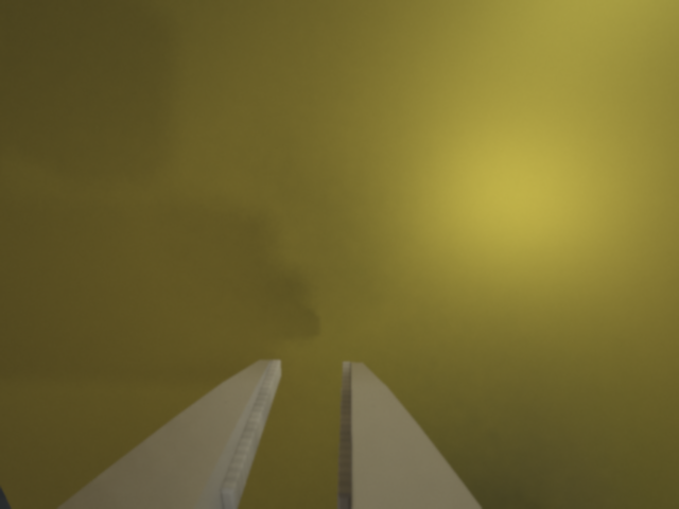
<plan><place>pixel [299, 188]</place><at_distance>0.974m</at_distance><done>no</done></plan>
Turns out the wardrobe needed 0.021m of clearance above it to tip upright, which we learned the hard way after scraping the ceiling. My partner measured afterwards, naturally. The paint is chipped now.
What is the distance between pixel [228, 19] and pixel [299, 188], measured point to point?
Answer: 0.046m
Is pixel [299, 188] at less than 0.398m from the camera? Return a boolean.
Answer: true
